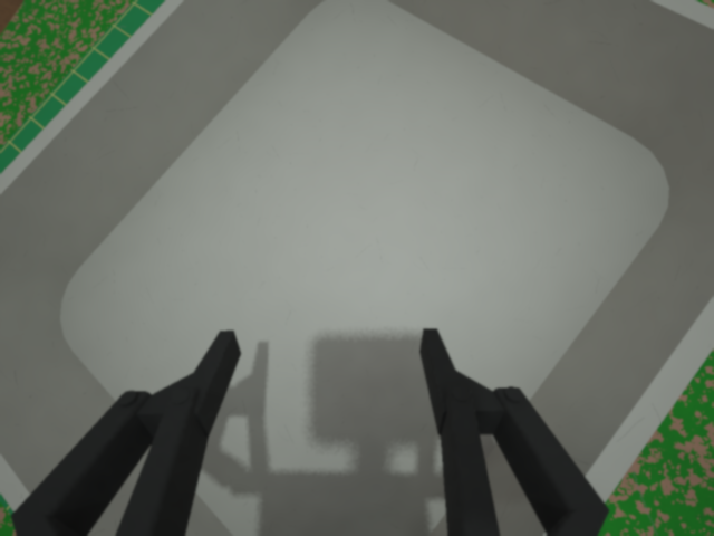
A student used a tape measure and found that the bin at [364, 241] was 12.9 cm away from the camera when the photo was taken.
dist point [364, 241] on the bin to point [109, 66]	10.8 cm
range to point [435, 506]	10.9 cm
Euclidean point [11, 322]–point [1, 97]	13.8 cm
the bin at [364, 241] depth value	12.9 cm
